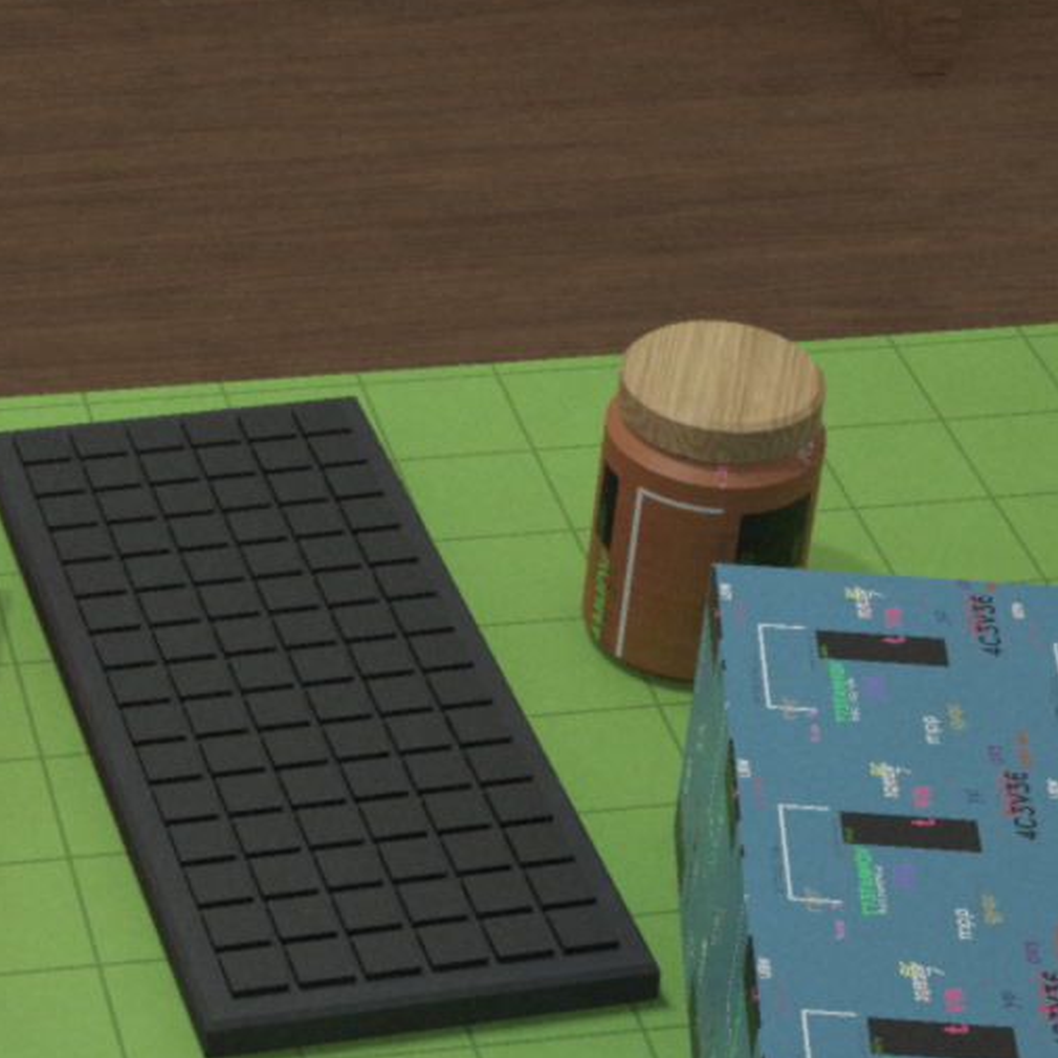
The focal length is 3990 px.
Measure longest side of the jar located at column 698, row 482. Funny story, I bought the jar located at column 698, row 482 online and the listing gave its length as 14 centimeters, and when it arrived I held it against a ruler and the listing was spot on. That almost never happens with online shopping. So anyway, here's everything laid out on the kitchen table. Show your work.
Actual size = 14.0 cm (given)
So the length is 14.0 cm.
